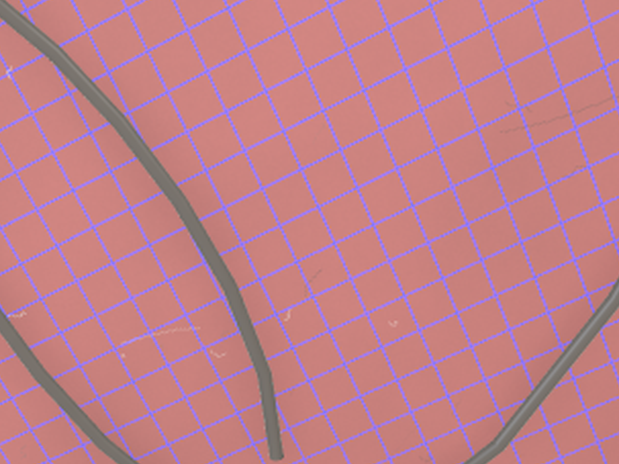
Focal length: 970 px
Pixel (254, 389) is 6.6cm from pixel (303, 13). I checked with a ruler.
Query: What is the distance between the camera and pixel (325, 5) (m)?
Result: Roughly 0.165 m
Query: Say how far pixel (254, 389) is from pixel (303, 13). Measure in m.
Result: 0.066 m
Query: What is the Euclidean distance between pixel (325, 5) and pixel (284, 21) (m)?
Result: Roughly 0.007 m
